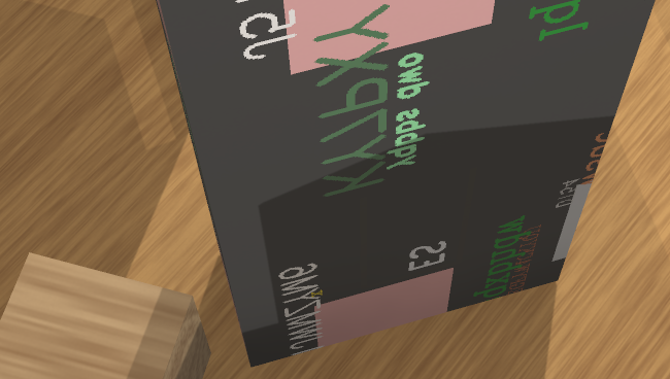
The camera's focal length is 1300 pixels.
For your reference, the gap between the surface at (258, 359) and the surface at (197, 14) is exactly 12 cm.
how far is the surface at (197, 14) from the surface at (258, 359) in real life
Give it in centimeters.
12

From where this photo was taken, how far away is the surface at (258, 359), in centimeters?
25.5

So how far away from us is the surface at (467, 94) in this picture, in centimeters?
18.3

